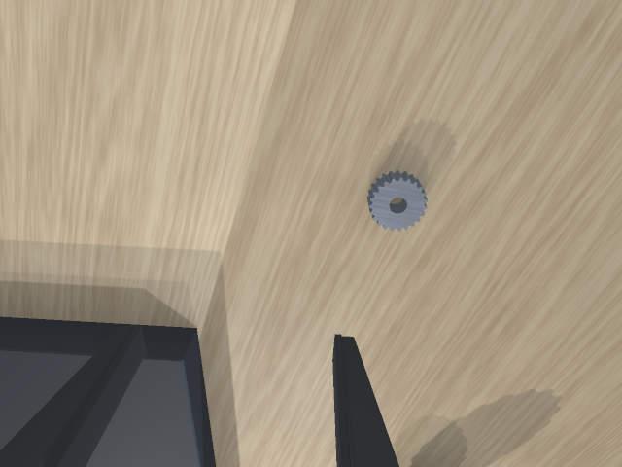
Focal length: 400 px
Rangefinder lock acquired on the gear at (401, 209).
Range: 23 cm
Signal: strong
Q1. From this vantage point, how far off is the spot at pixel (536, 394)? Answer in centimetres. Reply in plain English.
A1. The depth is 30.9 centimetres.

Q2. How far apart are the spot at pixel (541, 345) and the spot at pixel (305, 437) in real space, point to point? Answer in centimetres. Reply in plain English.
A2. Straight line: 20.6 centimetres.

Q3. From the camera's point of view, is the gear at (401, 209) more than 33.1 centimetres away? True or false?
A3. False.

